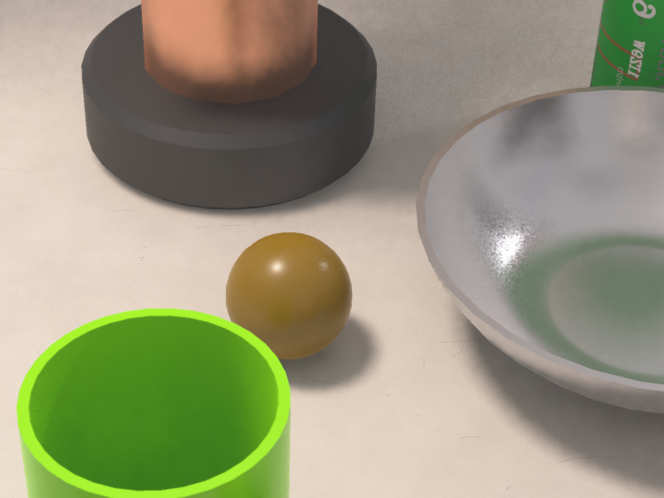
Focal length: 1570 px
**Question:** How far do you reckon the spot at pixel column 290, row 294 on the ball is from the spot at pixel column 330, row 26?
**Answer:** 169 millimetres.

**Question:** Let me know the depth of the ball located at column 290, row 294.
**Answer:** 508 millimetres.

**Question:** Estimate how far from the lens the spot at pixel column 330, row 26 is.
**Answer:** 639 millimetres.

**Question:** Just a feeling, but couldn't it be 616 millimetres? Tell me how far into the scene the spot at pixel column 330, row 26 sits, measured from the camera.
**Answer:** 639 millimetres.

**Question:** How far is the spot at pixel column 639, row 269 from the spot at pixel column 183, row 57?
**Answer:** 186 millimetres.

